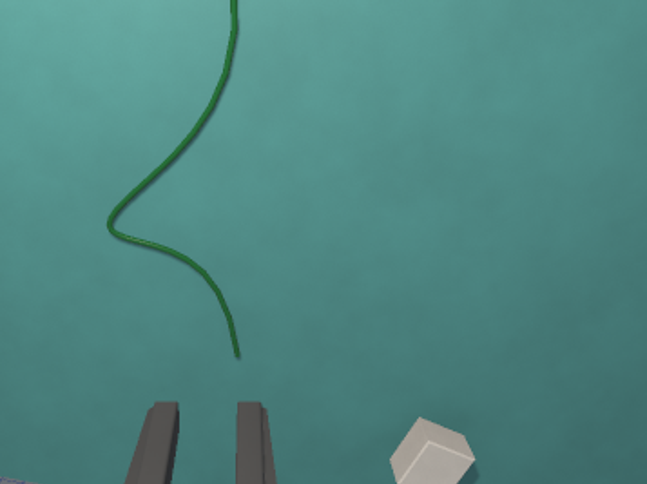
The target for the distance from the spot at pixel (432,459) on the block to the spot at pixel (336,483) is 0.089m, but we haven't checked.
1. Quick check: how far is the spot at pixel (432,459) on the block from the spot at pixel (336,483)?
about 0.085m
